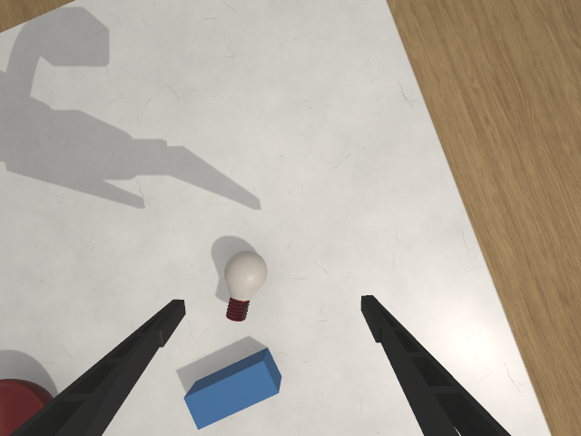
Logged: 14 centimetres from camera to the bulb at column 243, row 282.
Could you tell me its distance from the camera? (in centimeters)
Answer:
14
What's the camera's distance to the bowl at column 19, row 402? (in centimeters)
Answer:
17.2
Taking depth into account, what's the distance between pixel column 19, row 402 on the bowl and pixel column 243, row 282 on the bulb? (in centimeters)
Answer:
18
